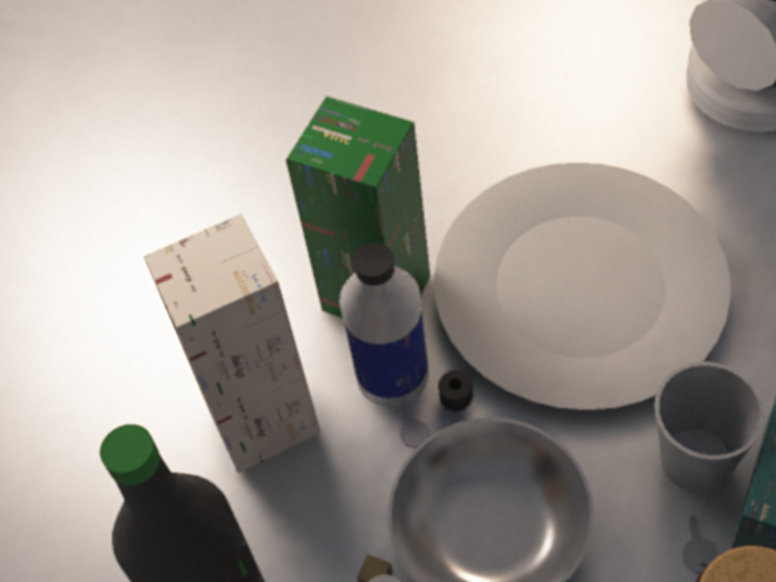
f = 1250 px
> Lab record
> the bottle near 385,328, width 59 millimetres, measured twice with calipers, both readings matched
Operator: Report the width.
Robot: 59 millimetres wide.
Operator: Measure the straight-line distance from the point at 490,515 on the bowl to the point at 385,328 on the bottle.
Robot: I get 173 millimetres.
